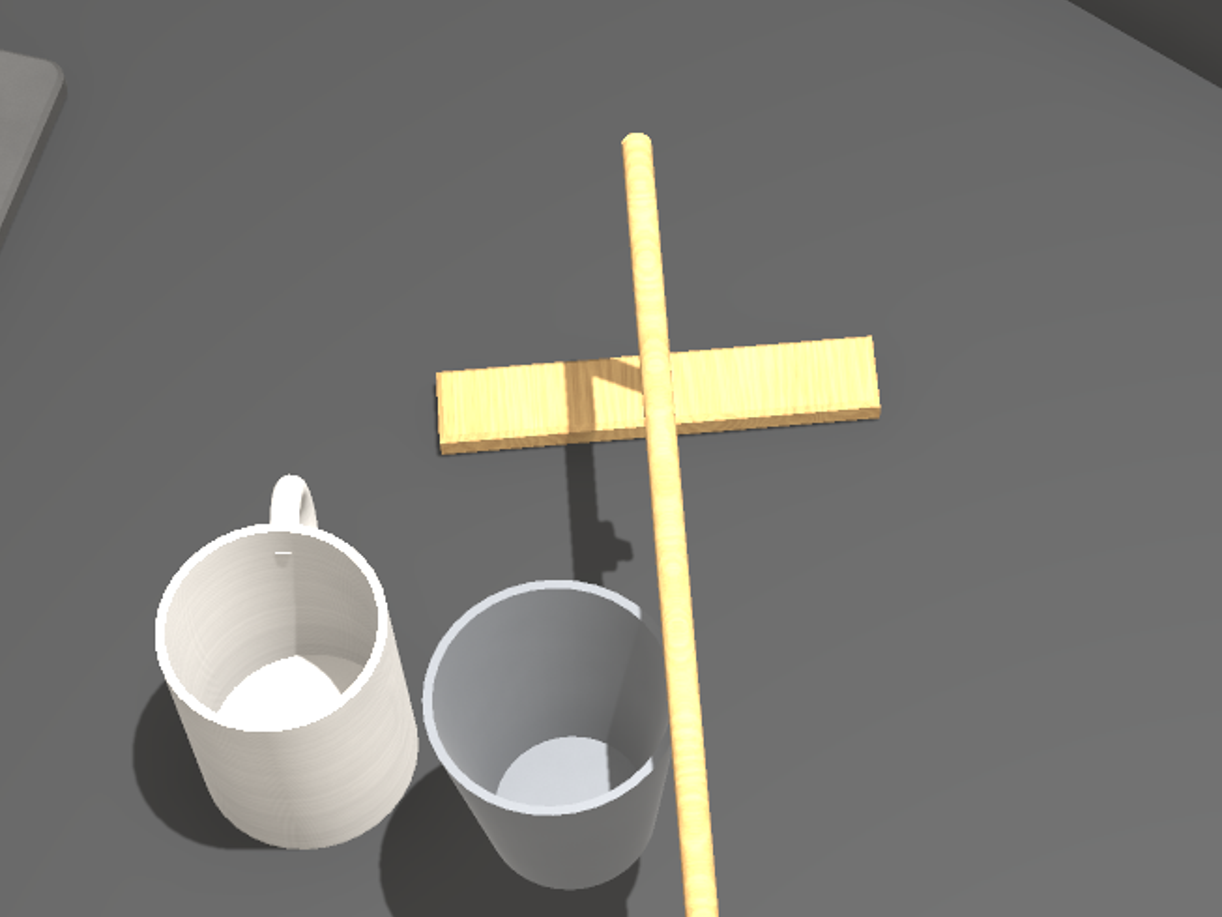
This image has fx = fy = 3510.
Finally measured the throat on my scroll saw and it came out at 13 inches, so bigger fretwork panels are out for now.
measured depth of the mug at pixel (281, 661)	49 inches.
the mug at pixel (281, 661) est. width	3 inches.
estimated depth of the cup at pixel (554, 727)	46 inches.
